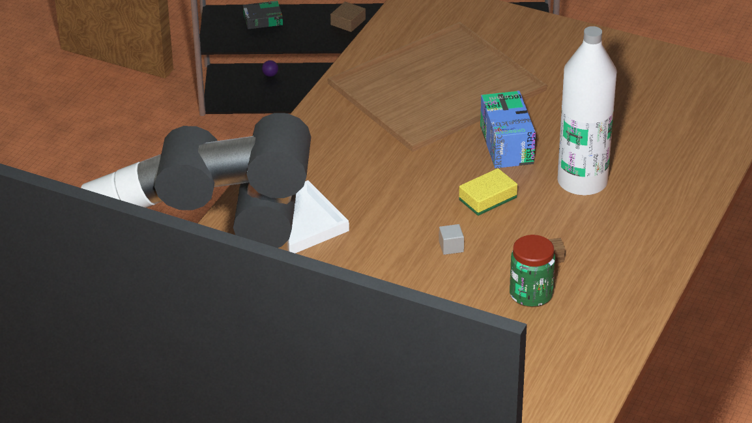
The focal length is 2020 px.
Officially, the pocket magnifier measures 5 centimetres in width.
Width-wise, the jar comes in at 7 centimetres.
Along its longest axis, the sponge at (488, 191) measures 9 centimetres.
